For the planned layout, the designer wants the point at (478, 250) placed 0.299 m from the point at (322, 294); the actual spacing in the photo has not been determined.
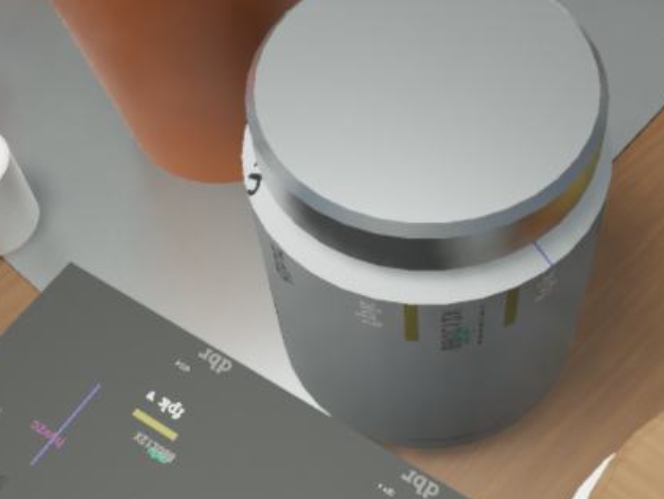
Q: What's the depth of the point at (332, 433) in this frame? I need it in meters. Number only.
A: 0.235
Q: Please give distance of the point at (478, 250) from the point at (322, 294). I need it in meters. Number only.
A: 0.036
